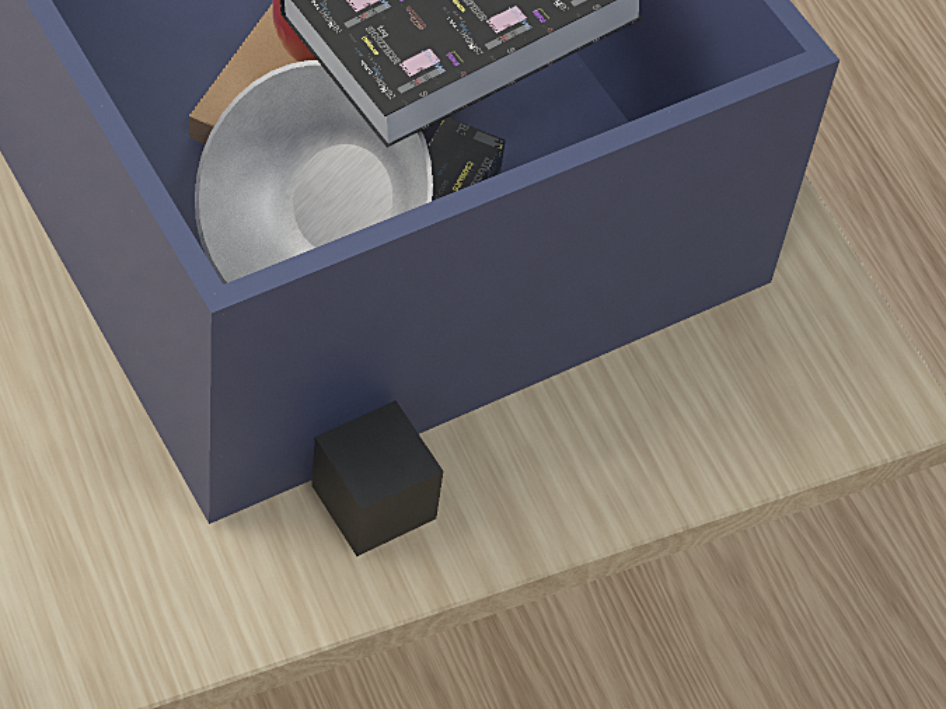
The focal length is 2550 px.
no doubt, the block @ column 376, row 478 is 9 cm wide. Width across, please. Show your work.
Physical size = 9.0 cm (as stated)
There's nothing to calculate: the width is 9.0 cm.
